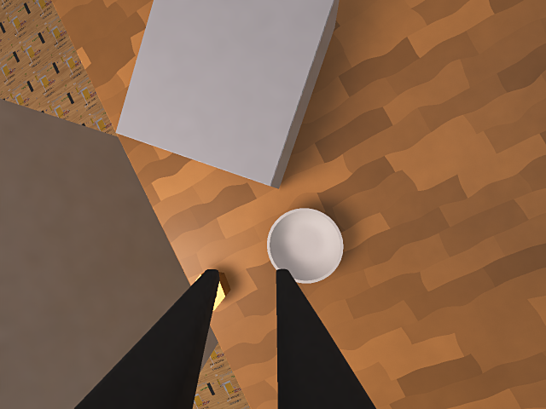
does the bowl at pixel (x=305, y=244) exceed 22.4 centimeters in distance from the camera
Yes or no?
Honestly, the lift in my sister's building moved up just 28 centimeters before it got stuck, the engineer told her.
yes
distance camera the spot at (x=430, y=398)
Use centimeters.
~25.9 centimeters
